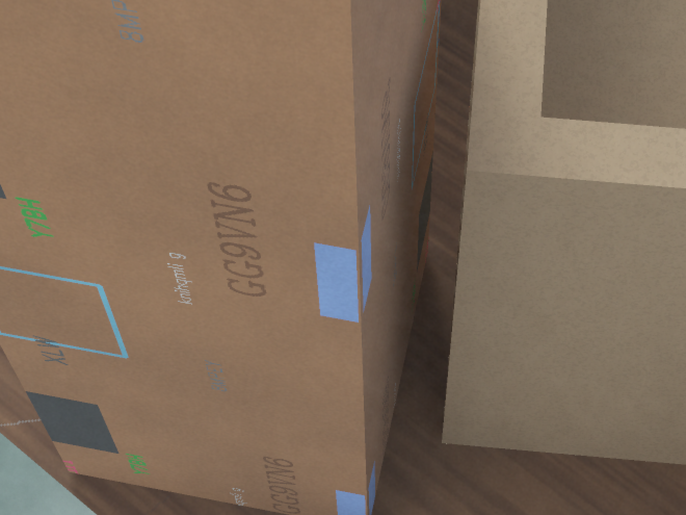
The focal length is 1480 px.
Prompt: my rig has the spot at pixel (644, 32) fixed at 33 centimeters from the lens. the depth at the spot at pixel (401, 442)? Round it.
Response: 29 centimeters

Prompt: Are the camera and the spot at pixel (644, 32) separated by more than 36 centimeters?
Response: No

